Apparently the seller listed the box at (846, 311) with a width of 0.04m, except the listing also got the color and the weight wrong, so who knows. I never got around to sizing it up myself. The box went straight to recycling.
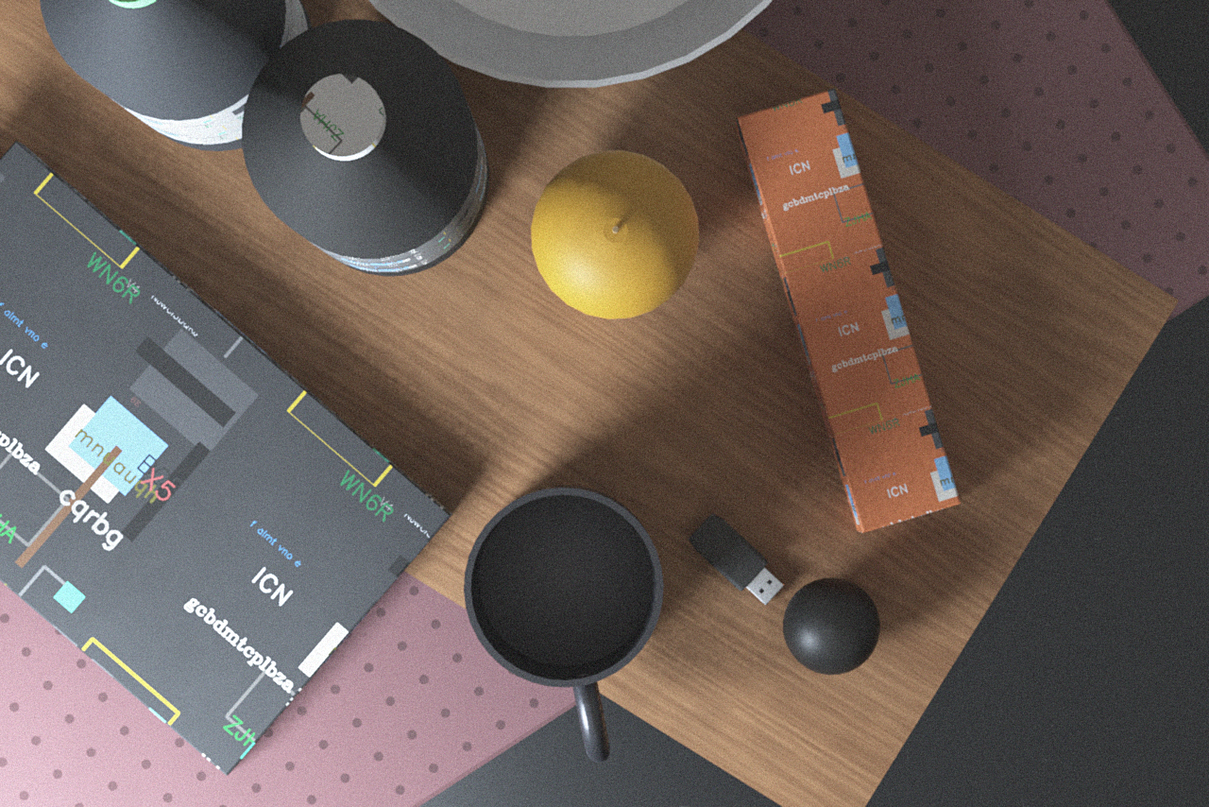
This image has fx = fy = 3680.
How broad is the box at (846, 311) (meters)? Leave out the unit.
0.05
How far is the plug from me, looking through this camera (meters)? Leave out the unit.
1.63
